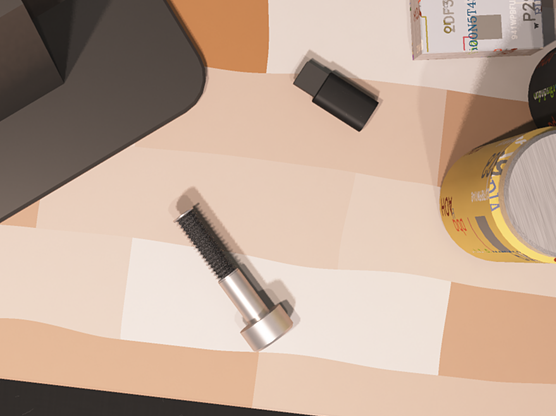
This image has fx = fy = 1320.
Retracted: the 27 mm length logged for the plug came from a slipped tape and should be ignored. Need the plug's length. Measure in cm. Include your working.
Depth ≈ 82.9 cm
Edge pixels: (300, 73), (369, 117)
Size in the image = sqrt((369 - 300)^2 + (117 - 73)^2) = 82 px
Real size = depth * size in the image / focal length = 82.9 * 82 / 1320 = 5.1 cm
